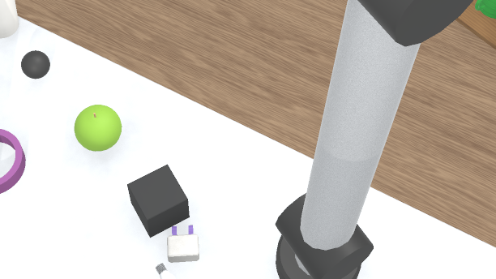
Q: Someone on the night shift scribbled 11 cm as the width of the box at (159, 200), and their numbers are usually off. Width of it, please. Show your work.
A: Distance from the camera ≈ 108.1 cm
Opposite edges: (136, 212), (181, 188)
Apparent size = sqrt((181 - 136)^2 + (212 - 188)^2) = 51 px
Focal length ≈ 820 px
Physical size = distance from the camera * apparent size / focal length = 108.1 * 51 / 820 = 6.7 cm
